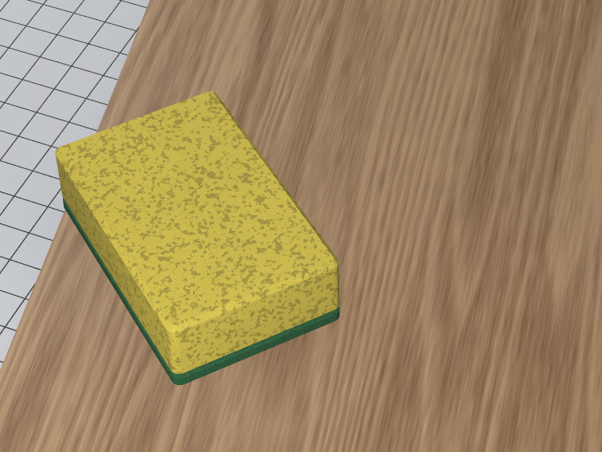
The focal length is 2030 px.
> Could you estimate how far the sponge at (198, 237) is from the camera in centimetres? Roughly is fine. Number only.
80
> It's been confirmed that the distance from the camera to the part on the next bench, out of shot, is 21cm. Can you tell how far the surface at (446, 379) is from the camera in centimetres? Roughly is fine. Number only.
79
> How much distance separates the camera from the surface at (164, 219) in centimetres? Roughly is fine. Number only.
81
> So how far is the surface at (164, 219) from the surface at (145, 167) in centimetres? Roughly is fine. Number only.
3
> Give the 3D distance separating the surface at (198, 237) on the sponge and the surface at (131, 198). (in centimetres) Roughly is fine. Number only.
4
